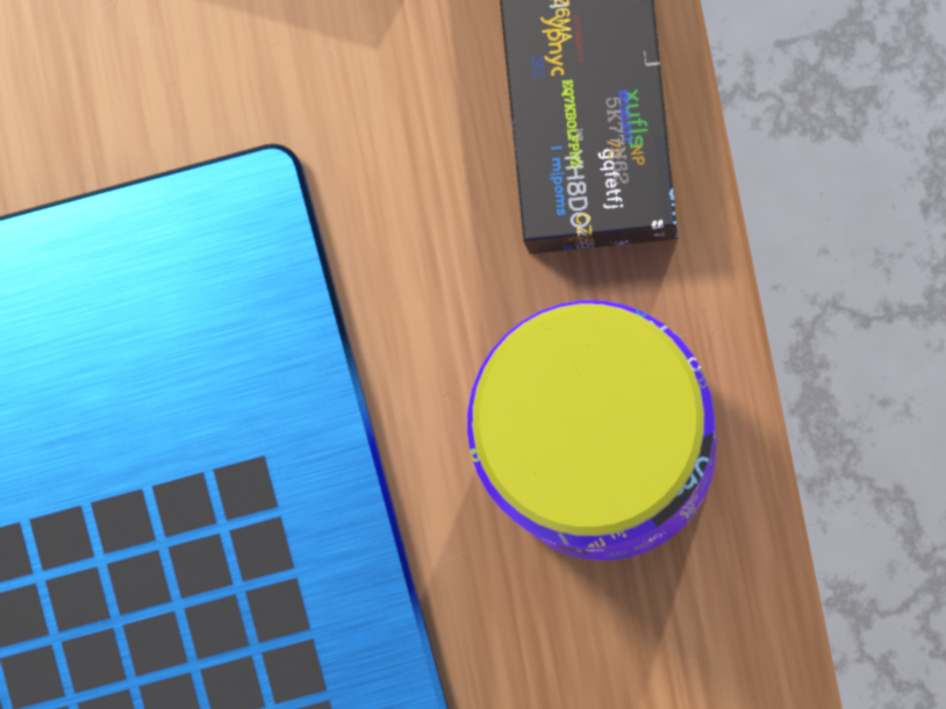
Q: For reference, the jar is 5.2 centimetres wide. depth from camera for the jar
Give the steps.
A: Physical size ≈ 5.2 cm (given)
Edges: (467, 430), (715, 430)
Size in the image = 715 - 467 = 248 px
Focal length ≈ 4070 px
Distance = focal length · physical size / size in the image = 4070 · 5.2 / 248 = 85.3 cm
